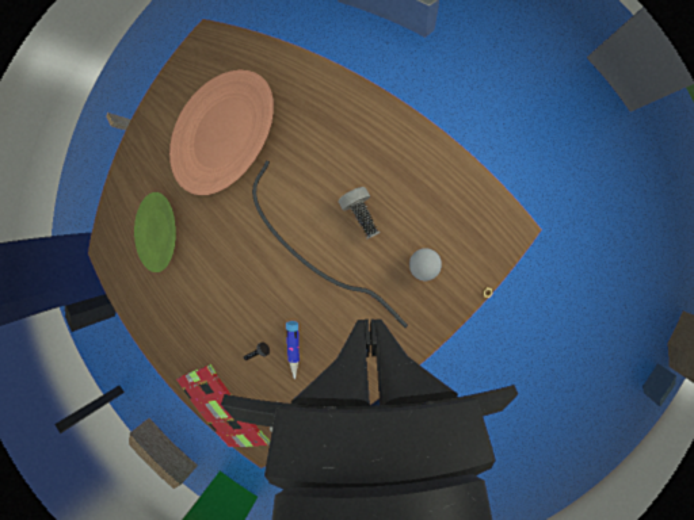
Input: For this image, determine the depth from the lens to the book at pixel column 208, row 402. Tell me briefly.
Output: About 16.1in.
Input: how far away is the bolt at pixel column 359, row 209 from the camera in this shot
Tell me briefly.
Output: Maybe 11.2in.
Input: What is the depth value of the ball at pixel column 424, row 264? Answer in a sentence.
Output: It's roughly 10.5in from the lens.
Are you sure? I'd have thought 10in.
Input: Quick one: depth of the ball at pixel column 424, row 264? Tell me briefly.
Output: 10.5in or so.
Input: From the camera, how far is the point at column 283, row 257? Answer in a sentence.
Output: It's roughly 13.4in from the lens.
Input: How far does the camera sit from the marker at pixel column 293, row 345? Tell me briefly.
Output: 13.3in.
